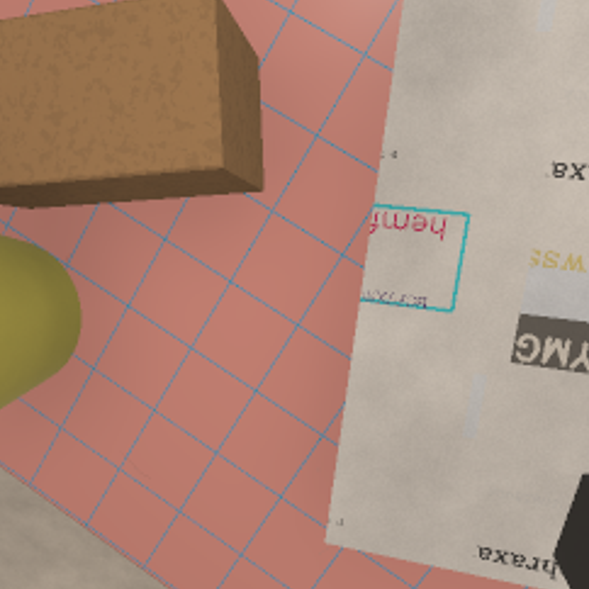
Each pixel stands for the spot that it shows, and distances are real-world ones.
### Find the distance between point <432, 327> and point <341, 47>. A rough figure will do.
about 4 in

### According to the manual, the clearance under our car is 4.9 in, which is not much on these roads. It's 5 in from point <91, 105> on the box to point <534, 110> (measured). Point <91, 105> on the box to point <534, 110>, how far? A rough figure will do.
5 in

